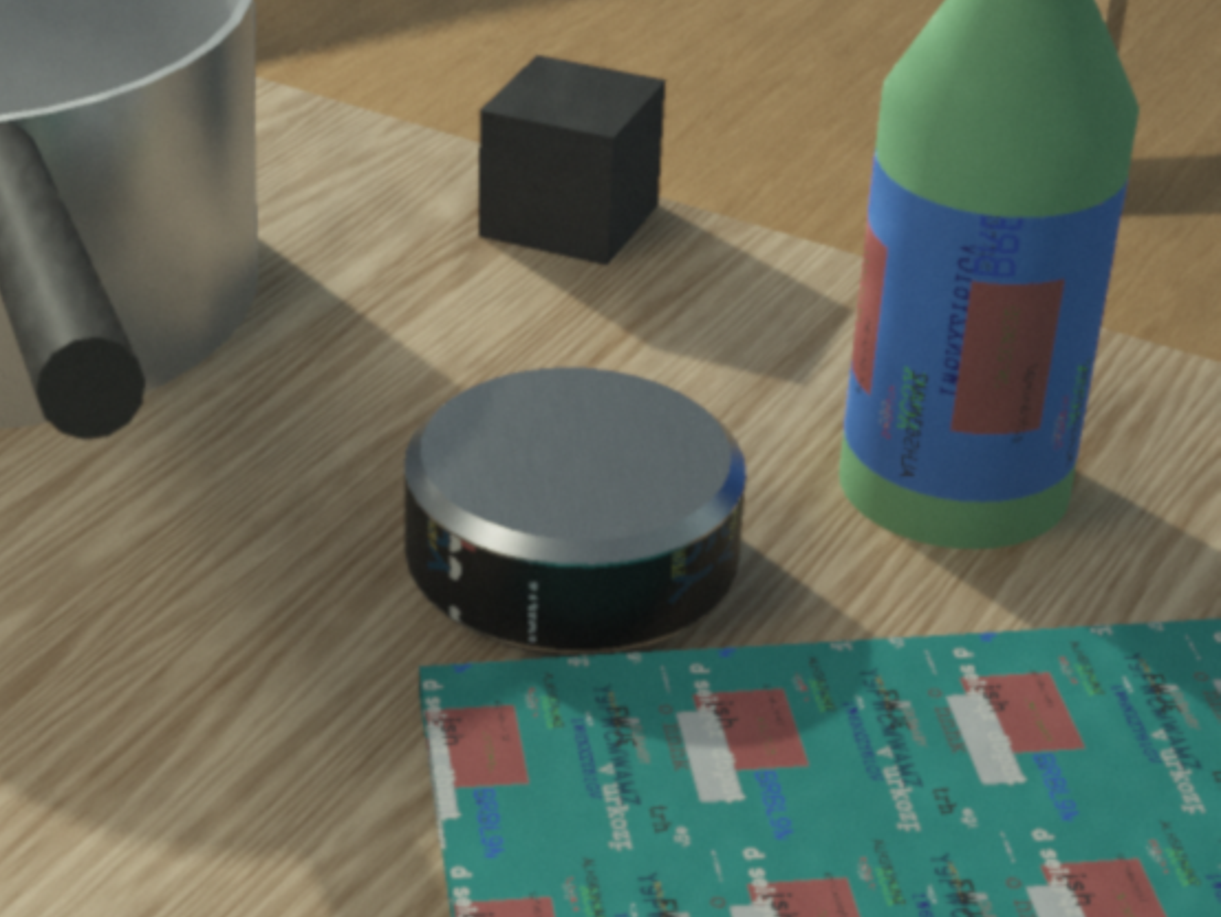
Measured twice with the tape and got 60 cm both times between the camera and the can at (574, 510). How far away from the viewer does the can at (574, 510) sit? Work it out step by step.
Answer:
Distance from the camera ~ 60.0 cm (given)
So the depth is 60.0 cm.
